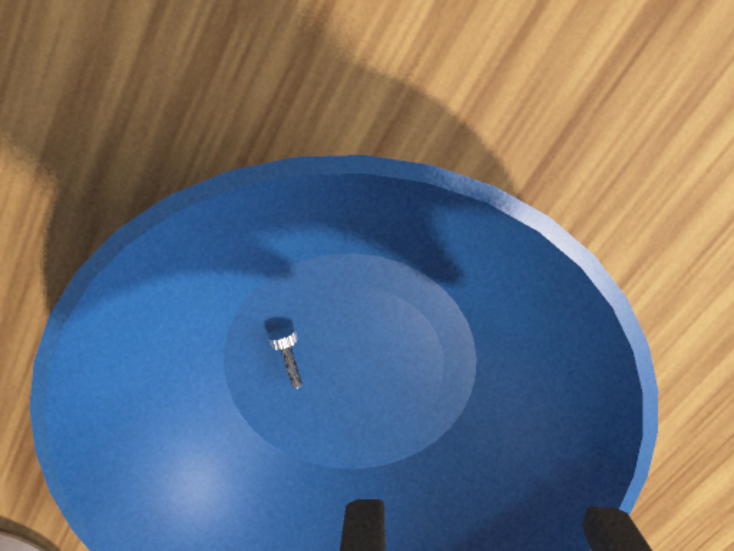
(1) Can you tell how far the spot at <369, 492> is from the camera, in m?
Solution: Its depth is about 0.153 m.
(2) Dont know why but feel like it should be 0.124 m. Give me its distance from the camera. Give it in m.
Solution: Depth: 0.153 m.
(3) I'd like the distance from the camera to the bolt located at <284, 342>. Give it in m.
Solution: About 0.13 m from the camera.
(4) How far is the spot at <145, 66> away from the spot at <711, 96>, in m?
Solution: Close to 0.128 m.
